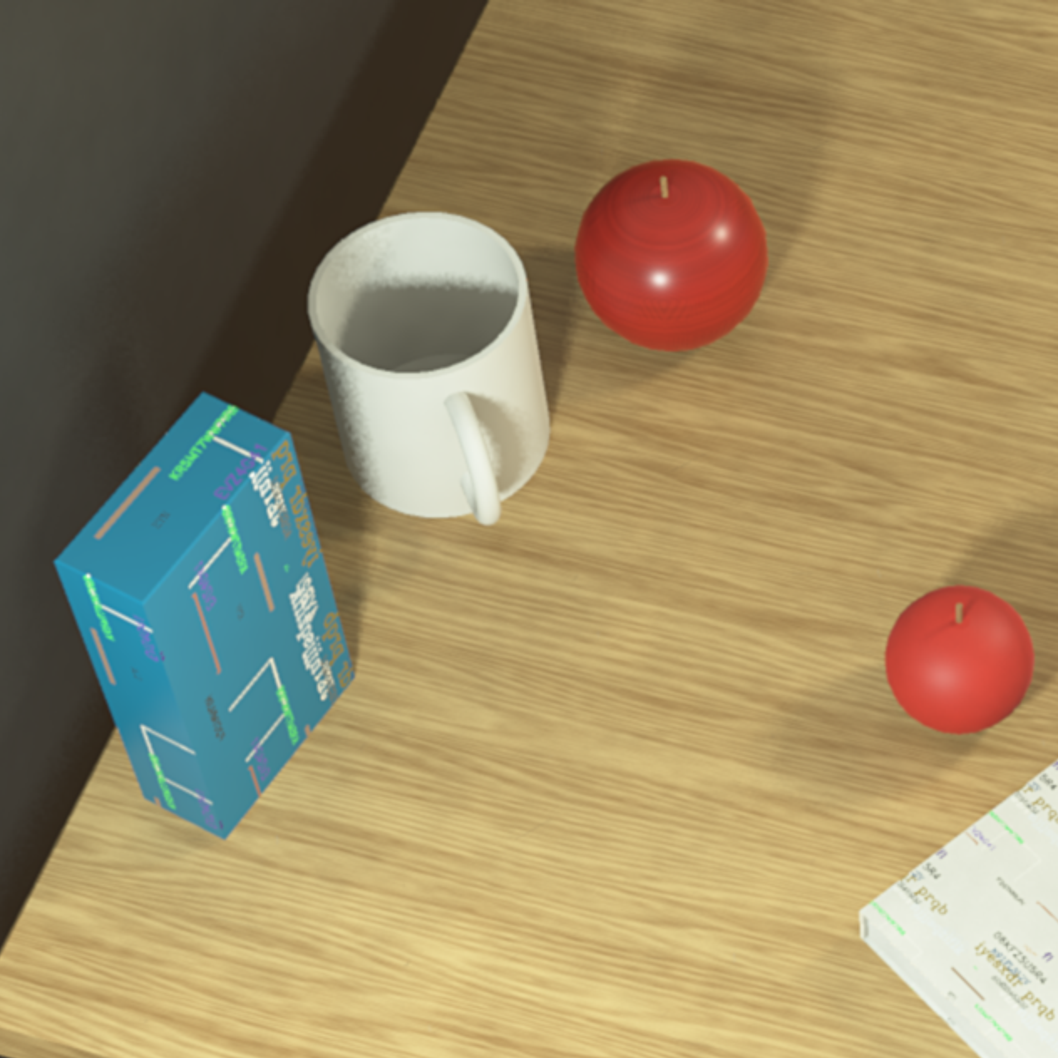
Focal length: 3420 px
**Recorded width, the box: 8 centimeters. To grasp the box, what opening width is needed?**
8 centimeters

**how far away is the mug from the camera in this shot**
approximately 117 centimeters

